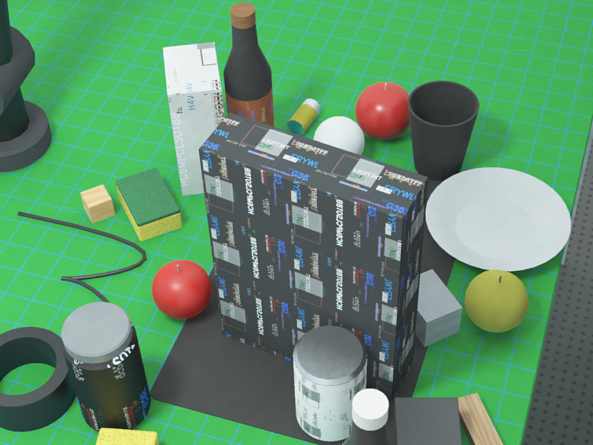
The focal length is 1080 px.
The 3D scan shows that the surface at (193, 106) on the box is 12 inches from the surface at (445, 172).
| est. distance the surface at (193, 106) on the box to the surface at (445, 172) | 12 inches |
